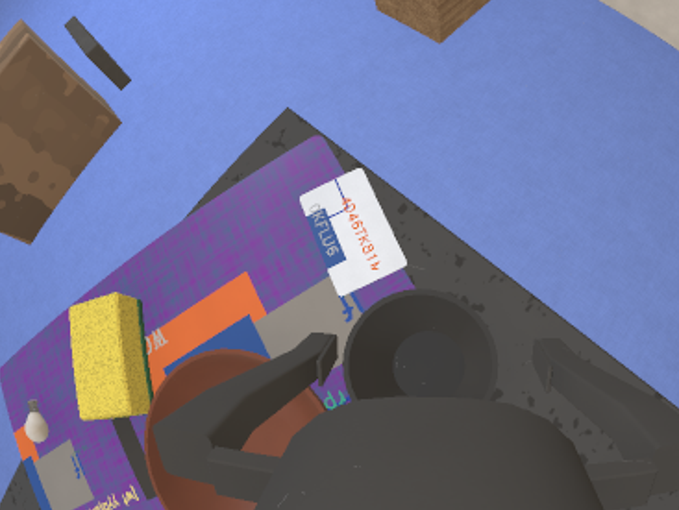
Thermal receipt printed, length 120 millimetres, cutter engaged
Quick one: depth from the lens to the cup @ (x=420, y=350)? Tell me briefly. About 285 millimetres from the camera.
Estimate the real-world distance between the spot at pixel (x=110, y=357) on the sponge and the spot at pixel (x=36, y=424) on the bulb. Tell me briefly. Roughly 141 millimetres in a straight line.
